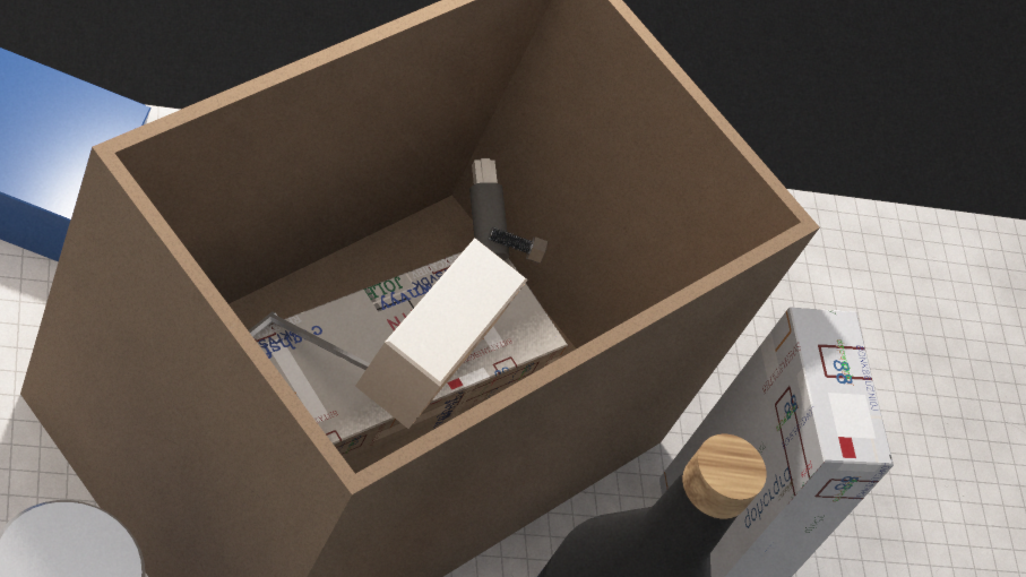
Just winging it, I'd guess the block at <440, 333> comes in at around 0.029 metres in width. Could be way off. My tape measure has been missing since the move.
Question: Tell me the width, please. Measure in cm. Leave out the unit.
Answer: 3.4

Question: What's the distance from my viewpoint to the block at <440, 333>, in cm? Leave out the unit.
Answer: 107.5

